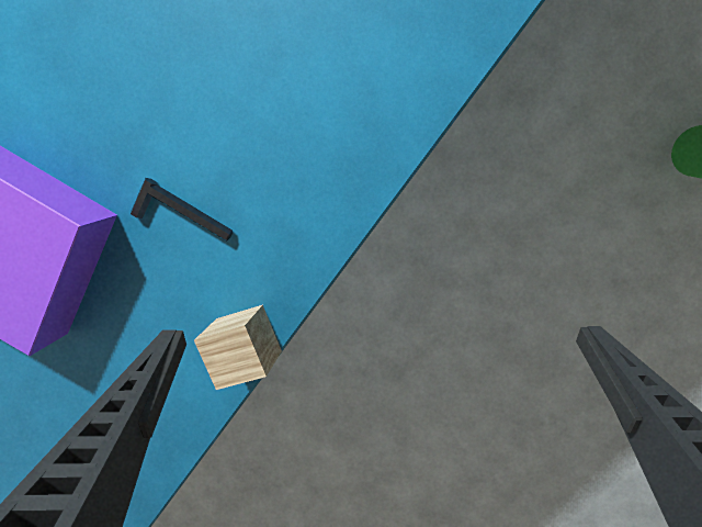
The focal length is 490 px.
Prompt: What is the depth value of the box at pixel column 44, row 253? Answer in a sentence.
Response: It's about 31 centimetres away.

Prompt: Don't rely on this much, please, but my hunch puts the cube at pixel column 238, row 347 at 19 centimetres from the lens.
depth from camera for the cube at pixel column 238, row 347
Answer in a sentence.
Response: It's 32 centimetres away.

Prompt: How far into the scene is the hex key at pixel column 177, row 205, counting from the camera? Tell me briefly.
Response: 33 centimetres or so.

